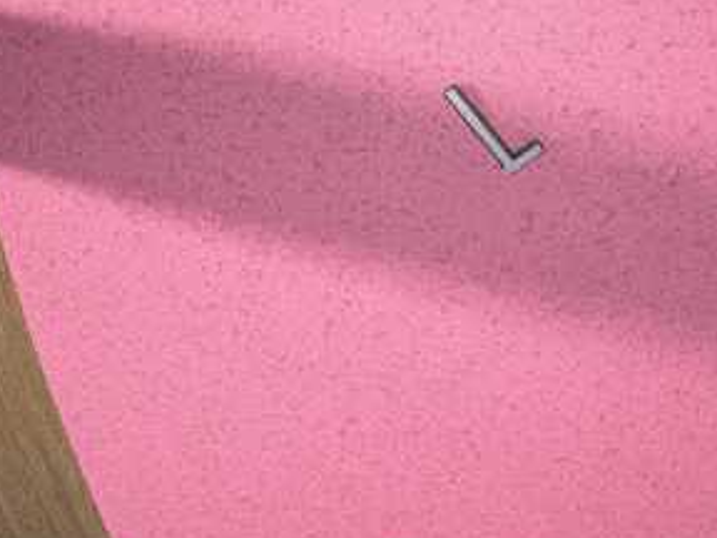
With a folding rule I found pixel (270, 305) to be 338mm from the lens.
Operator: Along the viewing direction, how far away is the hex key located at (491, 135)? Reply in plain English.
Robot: It's 278mm away.
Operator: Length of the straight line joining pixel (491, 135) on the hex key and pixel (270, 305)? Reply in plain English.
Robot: Straight line: 124mm.
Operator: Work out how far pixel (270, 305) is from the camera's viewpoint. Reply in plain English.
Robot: Using the given value, 338mm.
